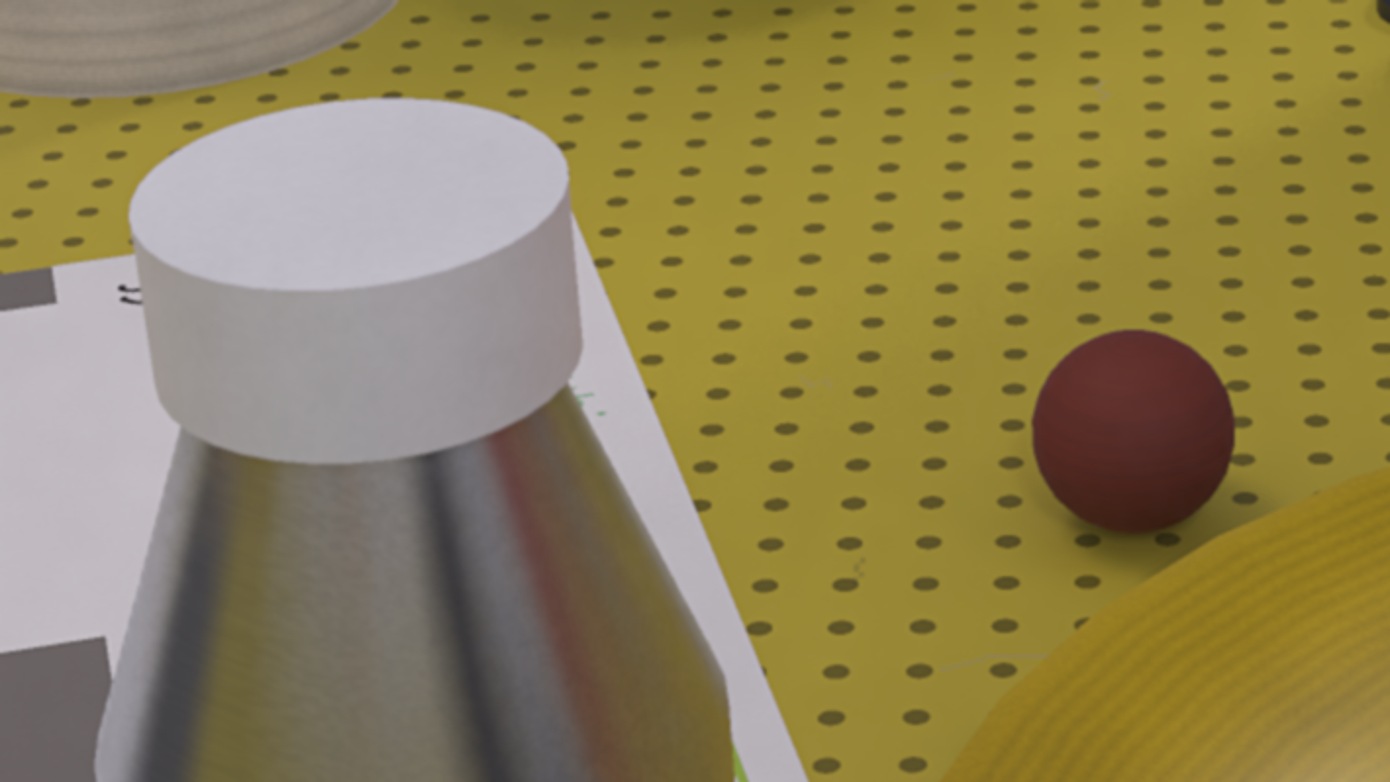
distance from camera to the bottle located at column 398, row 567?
27.1 cm.
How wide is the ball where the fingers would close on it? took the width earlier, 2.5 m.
It looks closer to 2.5 cm, so I'd double-check that 2.5 m.
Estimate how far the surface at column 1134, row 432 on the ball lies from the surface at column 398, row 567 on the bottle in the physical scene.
23 cm.
